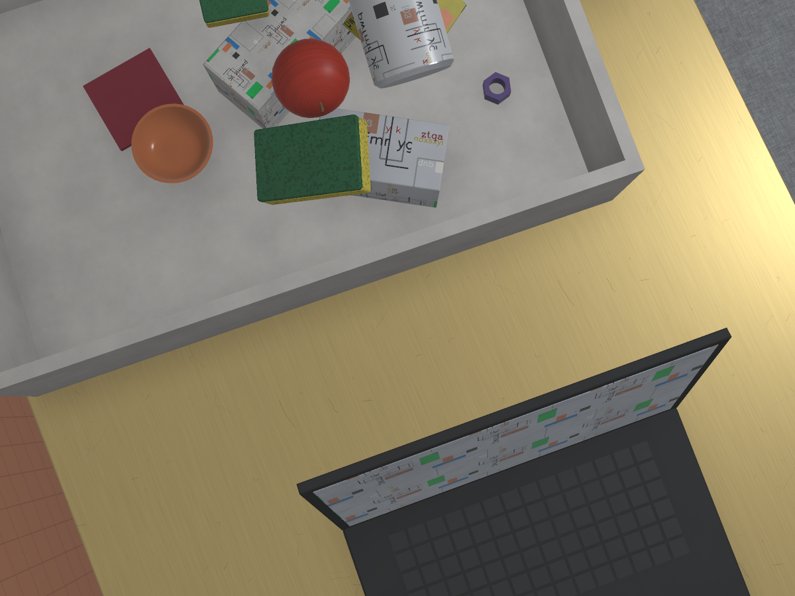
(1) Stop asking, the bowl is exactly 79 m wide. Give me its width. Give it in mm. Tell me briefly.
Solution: About 79 mm, going by the photo. Is 79 m a typo?
